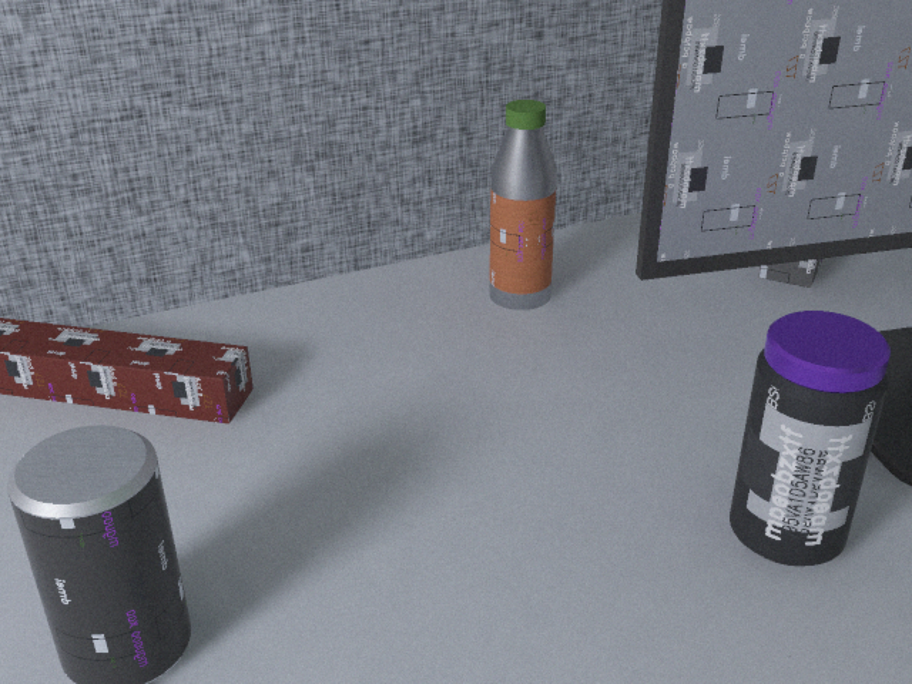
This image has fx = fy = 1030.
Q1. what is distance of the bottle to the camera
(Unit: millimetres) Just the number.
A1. 783

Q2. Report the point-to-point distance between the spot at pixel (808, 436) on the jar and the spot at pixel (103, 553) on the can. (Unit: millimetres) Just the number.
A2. 350

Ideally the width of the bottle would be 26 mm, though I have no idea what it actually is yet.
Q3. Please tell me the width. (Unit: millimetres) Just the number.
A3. 49

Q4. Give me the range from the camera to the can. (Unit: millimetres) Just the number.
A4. 461

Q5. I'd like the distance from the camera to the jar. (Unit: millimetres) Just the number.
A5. 529

